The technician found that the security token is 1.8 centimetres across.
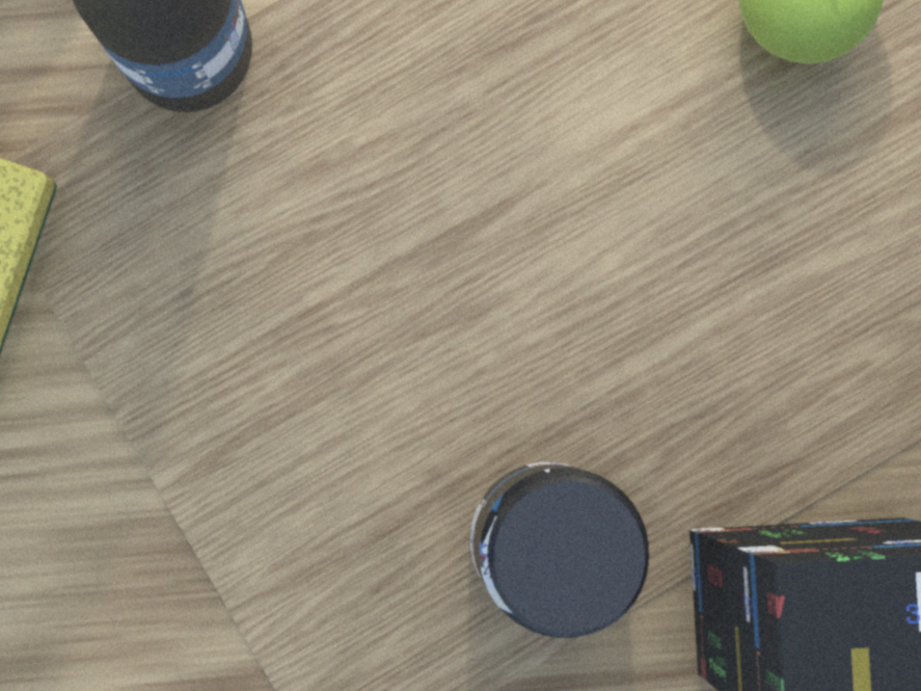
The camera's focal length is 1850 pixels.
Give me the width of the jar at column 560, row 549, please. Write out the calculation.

Depth ~ 73.9 cm
Endpoints: (470, 550), (648, 550)
Size in pixels = 648 - 470 = 178 px
Actual size = depth * size in pixels / focal length = 73.9 * 178 / 1850 = 7.1 cm
